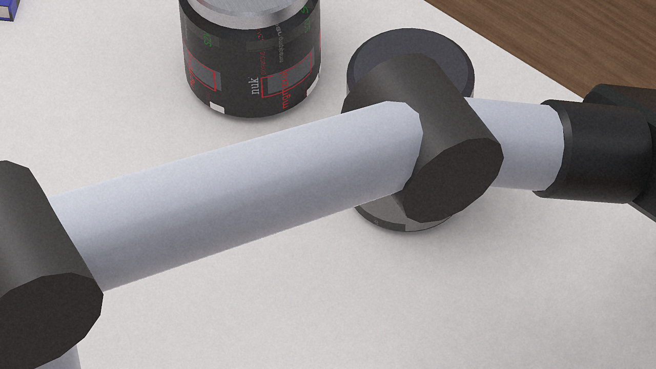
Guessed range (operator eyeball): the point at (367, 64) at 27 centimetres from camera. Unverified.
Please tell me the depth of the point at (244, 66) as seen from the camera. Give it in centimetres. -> 120.2 centimetres.
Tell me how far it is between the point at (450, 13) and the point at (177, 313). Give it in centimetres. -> 120.6 centimetres.
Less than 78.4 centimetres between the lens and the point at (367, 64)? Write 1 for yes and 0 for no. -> 0
